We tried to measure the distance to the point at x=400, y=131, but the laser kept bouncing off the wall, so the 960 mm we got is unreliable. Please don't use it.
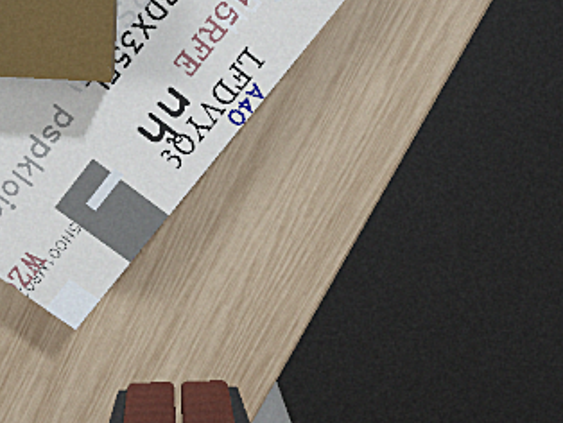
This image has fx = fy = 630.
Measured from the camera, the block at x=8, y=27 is 166 mm away.
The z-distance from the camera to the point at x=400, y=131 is 258 mm.
